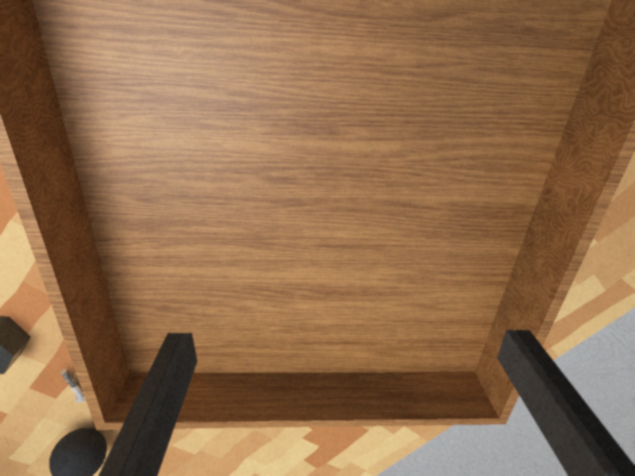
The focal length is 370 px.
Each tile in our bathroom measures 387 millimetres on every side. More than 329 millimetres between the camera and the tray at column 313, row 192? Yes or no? no
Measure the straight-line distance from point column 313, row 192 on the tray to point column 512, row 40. about 139 millimetres
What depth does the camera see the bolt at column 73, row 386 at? about 305 millimetres
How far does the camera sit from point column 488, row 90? about 212 millimetres
